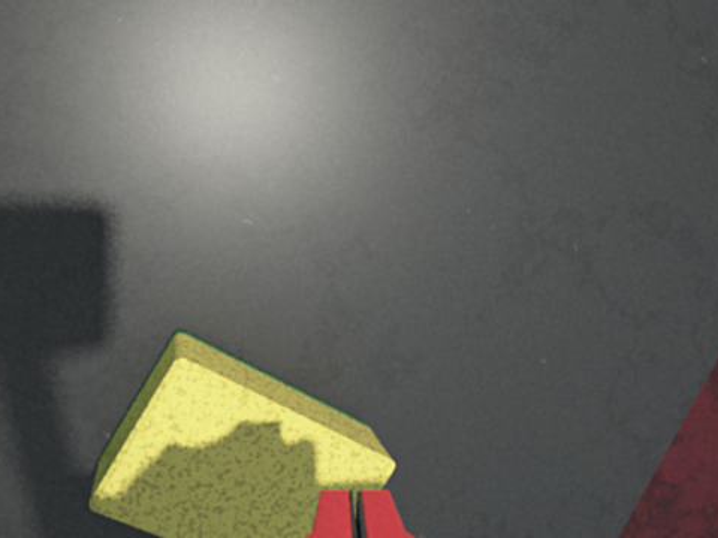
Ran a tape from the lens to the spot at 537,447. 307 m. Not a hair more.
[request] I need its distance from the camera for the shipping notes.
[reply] Roughly 307 millimeters. The 307 m figure must have the wrong number or unit.
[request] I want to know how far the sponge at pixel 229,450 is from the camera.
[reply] Approximately 214 millimeters.
